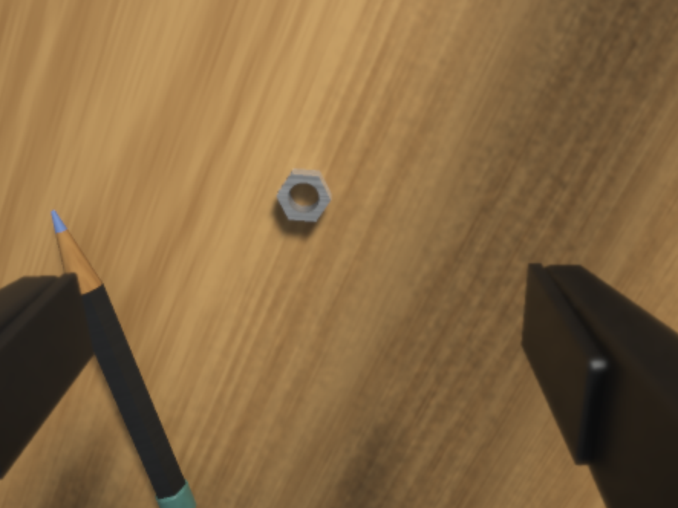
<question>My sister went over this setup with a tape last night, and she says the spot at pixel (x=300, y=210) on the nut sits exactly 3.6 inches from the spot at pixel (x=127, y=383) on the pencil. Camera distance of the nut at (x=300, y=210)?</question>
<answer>8.4 inches</answer>
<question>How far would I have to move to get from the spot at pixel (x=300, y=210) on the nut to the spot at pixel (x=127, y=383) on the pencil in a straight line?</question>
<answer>3.6 inches</answer>
